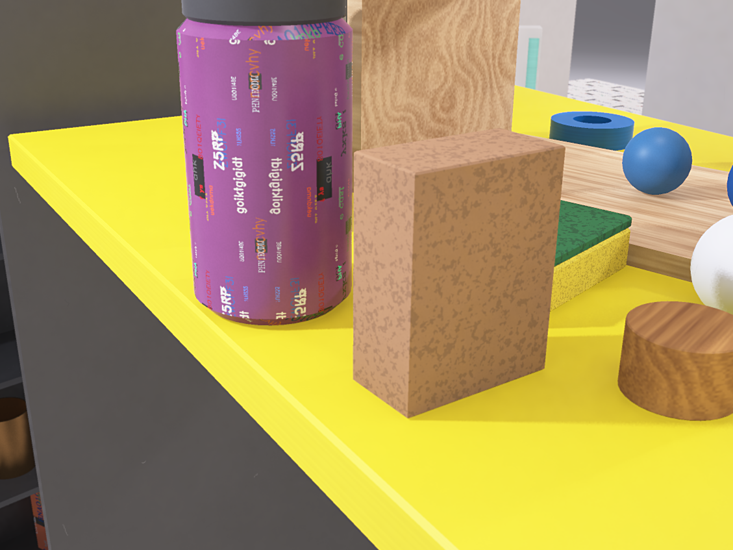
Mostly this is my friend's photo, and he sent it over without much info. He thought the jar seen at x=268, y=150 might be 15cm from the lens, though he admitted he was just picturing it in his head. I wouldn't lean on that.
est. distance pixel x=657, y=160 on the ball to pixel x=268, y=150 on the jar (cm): 28.1
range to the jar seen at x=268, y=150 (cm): 38.8
